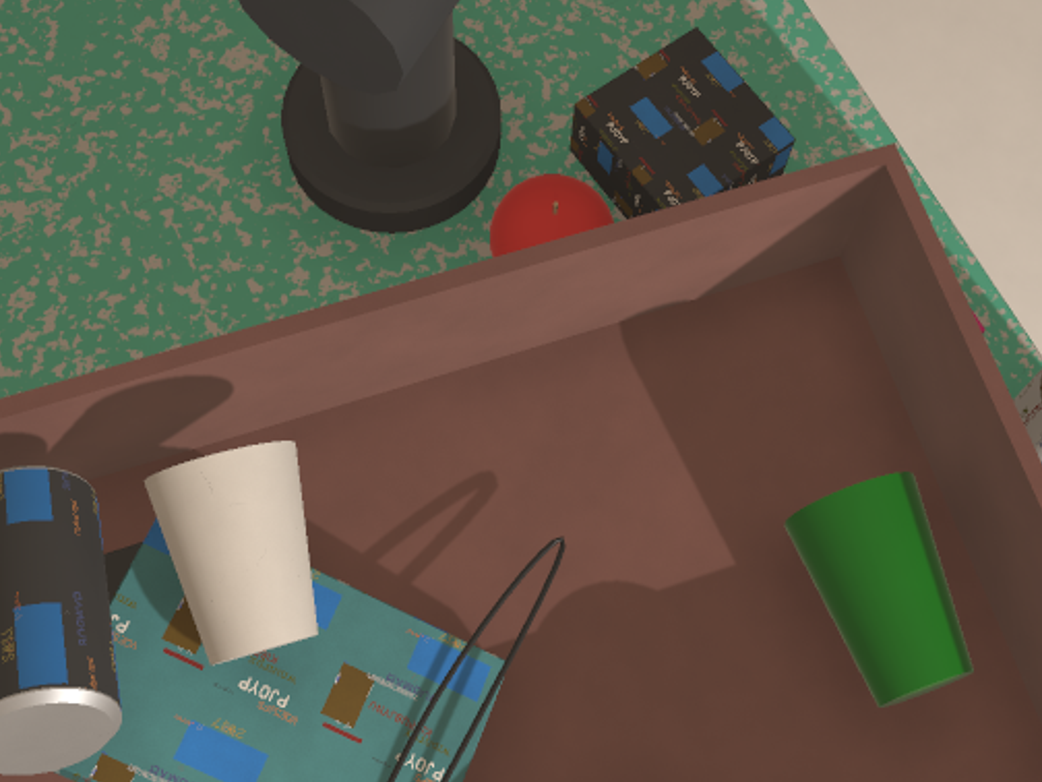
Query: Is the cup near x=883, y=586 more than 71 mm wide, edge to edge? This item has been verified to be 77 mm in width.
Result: yes
